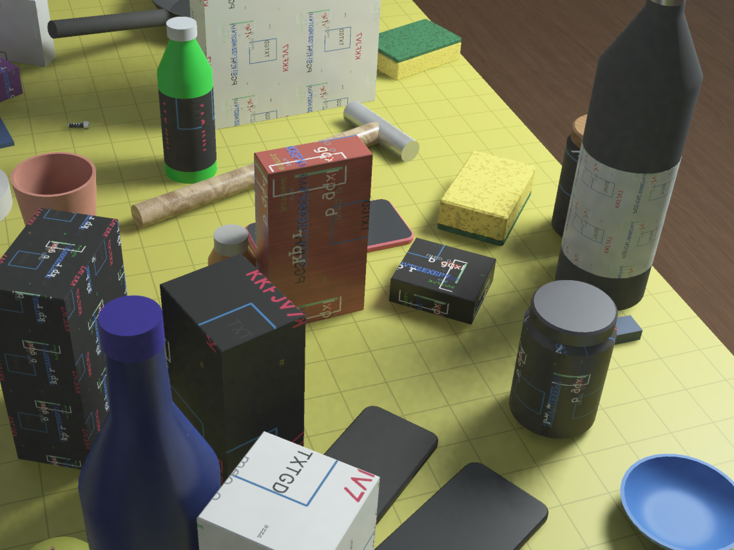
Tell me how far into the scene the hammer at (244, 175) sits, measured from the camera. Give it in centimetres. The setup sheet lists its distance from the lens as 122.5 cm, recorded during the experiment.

122.5 cm

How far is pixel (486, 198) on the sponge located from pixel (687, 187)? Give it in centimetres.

Roughly 161.7 cm

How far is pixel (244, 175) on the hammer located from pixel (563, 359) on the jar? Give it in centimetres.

Roughly 49.9 cm

